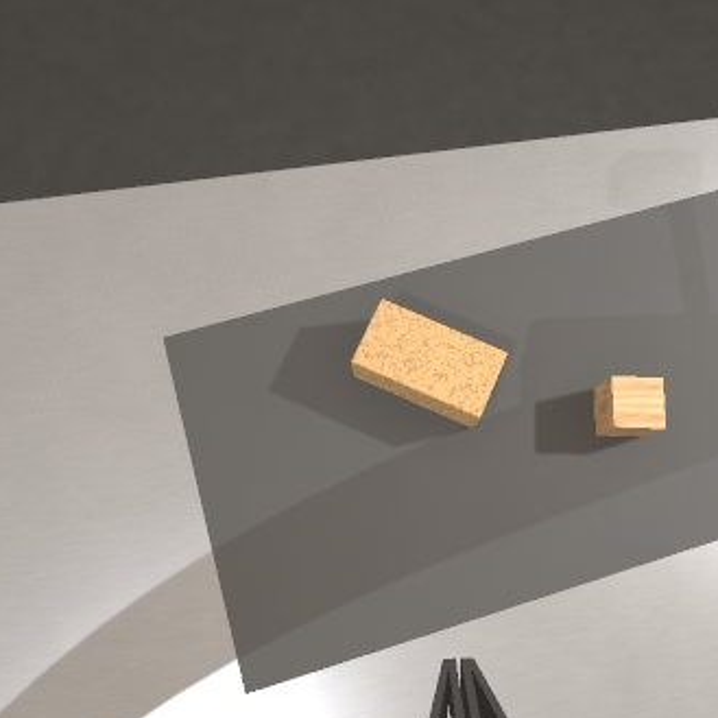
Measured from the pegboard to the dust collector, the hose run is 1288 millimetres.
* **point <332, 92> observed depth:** 1623 millimetres.
